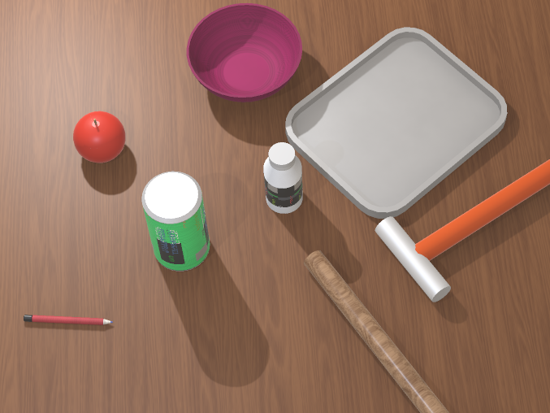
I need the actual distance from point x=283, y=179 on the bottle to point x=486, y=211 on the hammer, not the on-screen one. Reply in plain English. About 0.8 ft.
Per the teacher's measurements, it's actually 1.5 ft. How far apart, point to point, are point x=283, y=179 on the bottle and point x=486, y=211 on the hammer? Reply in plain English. It's 1.5 ft.
